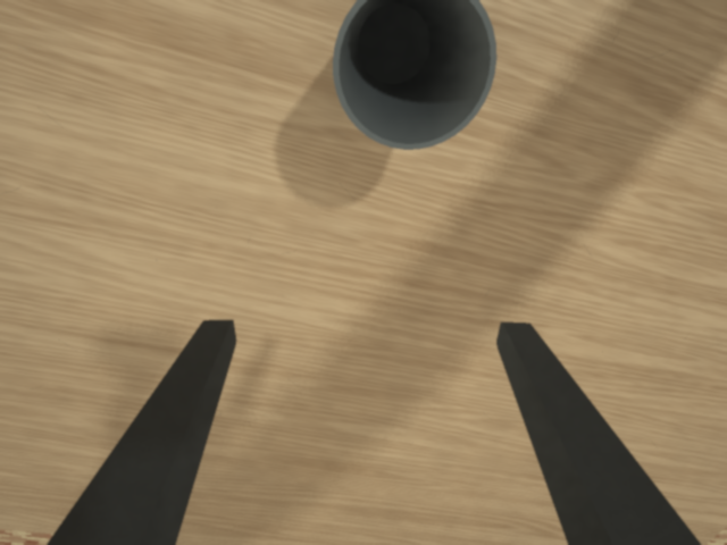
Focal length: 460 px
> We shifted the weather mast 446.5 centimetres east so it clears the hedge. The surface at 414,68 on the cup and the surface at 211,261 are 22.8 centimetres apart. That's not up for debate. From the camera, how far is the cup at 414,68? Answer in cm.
32 cm
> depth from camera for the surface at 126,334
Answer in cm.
43.8 cm
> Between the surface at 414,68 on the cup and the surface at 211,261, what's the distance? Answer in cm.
22.8 cm
